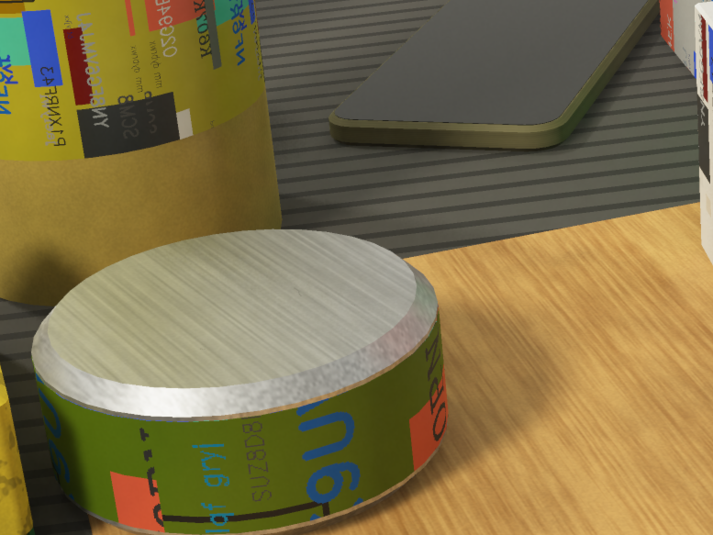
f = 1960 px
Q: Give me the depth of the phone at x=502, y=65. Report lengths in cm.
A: 61.9
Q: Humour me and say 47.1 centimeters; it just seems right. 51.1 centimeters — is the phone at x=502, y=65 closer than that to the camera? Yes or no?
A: No
